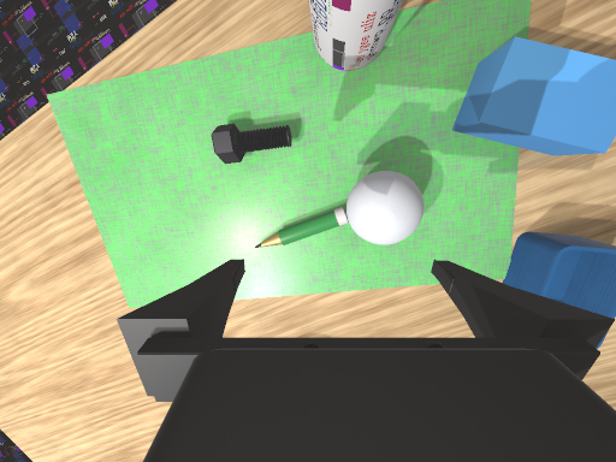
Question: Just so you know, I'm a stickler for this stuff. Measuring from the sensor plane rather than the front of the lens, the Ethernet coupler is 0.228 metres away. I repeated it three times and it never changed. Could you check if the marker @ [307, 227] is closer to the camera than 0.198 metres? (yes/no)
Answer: No

